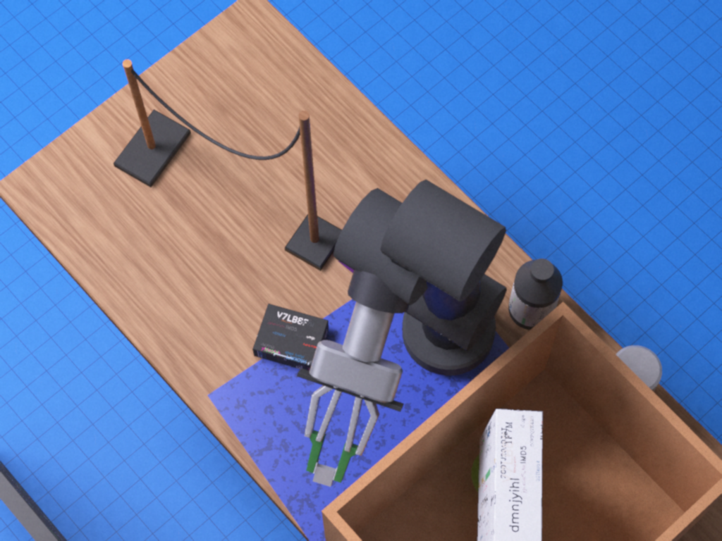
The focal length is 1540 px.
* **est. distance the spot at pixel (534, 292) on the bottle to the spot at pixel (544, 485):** 0.26 m
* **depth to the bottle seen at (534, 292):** 2.03 m
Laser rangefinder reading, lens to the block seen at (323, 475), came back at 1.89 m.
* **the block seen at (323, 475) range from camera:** 1.89 m
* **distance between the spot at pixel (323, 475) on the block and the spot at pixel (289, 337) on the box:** 0.28 m
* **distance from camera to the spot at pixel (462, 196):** 2.22 m
